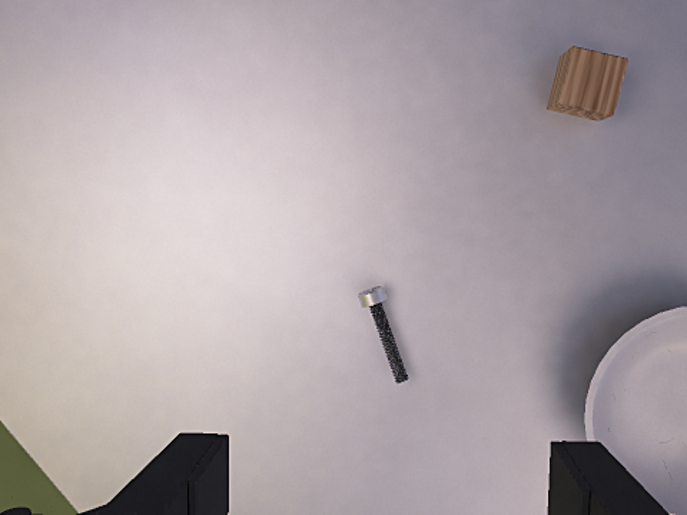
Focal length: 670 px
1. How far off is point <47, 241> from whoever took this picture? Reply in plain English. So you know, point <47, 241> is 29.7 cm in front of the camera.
It's 29.7 cm, as stated.
